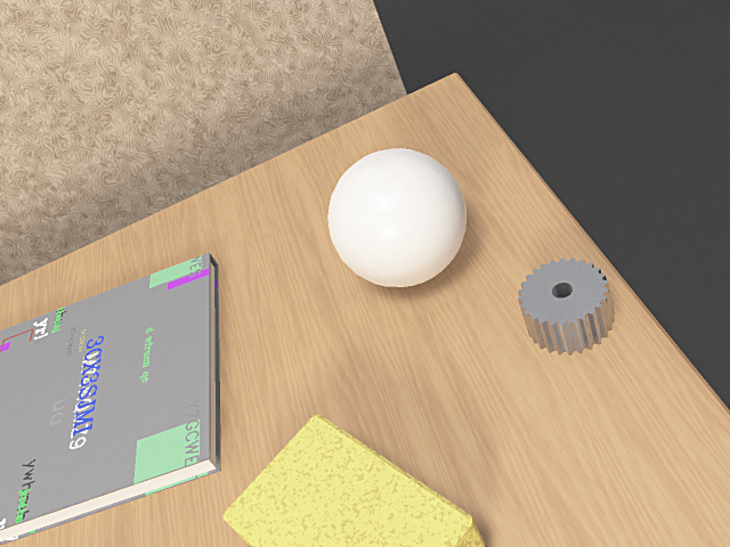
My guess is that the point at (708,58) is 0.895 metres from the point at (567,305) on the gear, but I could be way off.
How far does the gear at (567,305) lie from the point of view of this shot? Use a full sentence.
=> Measured from the camera, the gear at (567,305) is 0.34 metres away.
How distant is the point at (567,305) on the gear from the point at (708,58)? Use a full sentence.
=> The distance from the point at (567,305) on the gear to the point at (708,58) is 1.428 metres.
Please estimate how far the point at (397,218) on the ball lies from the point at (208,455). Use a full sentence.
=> In the real scene, the point at (397,218) on the ball and the point at (208,455) are separated by 0.135 metres, point to point.
